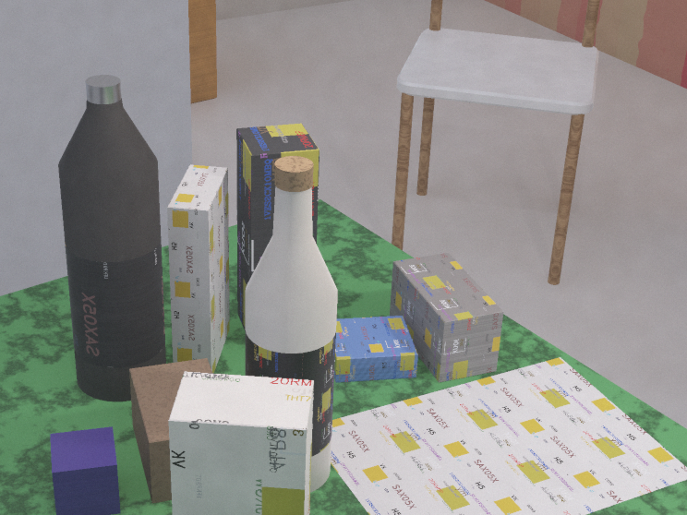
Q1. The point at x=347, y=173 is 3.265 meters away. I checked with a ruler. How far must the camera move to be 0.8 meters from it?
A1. It works out to 2.465 meters.

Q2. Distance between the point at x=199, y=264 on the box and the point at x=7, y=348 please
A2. I get 0.247 meters.

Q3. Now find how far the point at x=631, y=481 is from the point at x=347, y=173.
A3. I get 2.262 meters.

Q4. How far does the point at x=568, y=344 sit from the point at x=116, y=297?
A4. Straight line: 1.635 meters.

